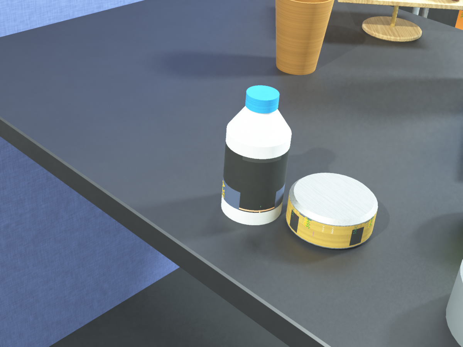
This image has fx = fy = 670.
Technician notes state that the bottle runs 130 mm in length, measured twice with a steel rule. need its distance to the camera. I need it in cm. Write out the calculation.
Real span = 13.0 cm (from the question)
Edges: (251, 225), (262, 85)
Span in the image = √((262 - 251)² + (225 - 85)²) = 140 px
Distance = focal length × real span / span in the image = 670 × 13.0 / 140 = 62.2 cm
